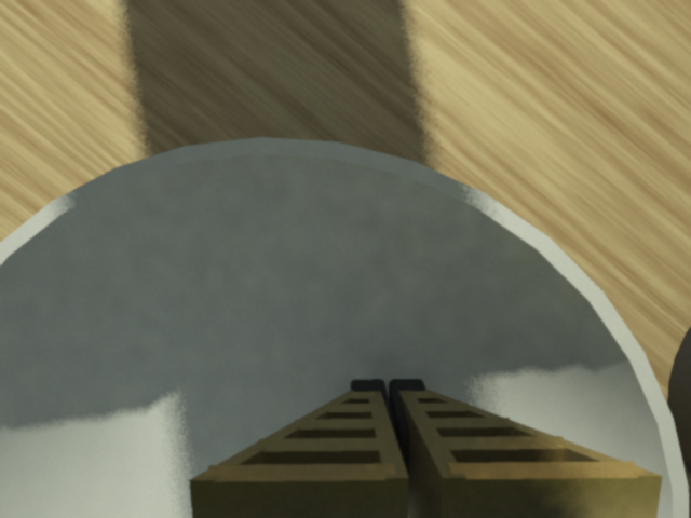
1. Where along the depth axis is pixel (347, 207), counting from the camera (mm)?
82 mm
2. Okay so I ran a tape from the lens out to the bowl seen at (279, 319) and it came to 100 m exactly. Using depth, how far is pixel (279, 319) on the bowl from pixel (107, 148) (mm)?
66 mm
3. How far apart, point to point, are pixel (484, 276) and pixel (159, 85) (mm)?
96 mm
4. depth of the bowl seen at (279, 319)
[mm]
I think there's been a mix-up: it looks like 102 mm, not 100 m.
